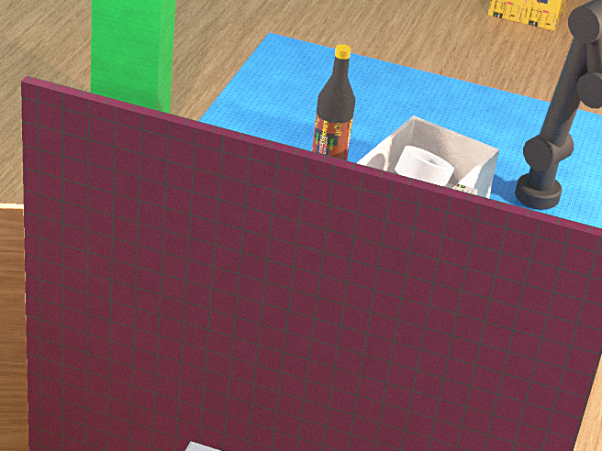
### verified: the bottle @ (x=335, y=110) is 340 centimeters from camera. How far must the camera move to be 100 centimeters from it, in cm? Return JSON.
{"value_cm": 240}

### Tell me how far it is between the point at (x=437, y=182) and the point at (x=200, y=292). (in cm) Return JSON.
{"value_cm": 80}

